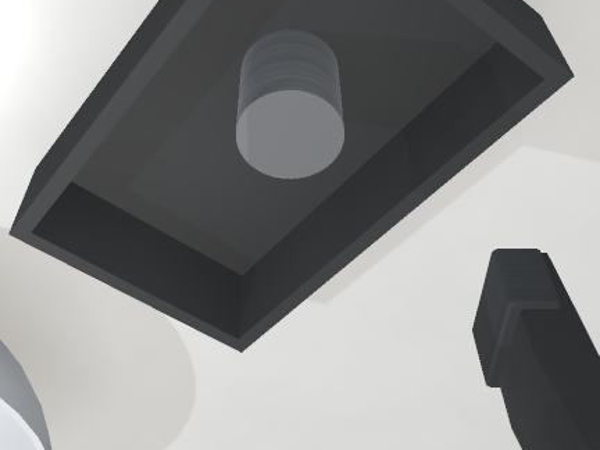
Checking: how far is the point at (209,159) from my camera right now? 259 mm
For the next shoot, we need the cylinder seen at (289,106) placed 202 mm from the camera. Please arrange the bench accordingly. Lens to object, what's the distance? 206 mm
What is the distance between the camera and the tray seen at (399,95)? 244 mm
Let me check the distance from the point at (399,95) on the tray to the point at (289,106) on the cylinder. 51 mm
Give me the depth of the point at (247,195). 270 mm
